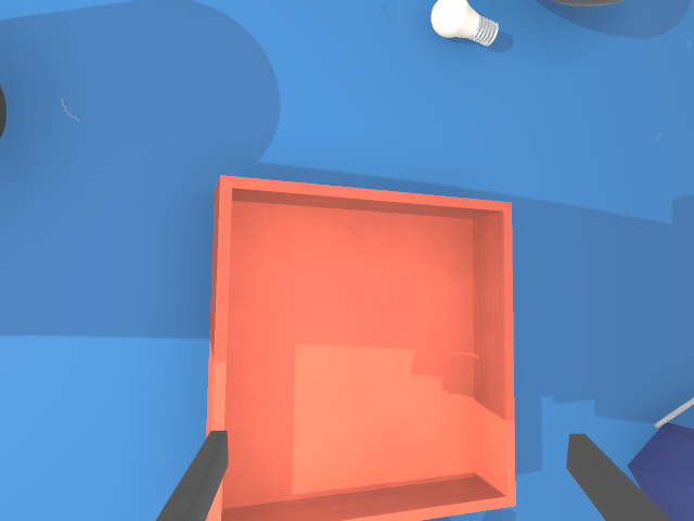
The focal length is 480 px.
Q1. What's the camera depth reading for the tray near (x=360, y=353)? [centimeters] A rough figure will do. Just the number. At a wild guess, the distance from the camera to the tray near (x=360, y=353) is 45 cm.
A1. 26

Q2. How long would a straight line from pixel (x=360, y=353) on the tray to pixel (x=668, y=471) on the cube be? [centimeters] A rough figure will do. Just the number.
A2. 21

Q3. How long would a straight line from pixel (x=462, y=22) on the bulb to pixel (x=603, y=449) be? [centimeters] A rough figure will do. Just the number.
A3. 28

